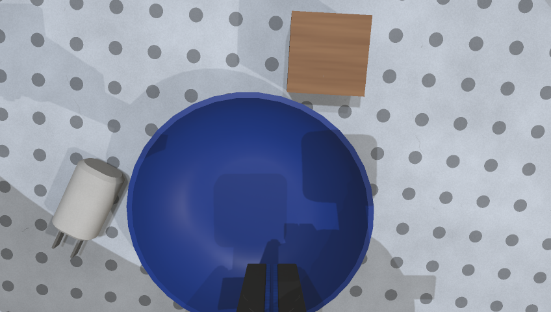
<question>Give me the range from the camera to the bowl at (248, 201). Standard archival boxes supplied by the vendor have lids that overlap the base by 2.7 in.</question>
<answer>around 9.5 in</answer>
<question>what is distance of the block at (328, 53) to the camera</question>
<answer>around 7.5 in</answer>
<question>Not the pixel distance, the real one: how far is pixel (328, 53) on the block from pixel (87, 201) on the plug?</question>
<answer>around 6.4 in</answer>
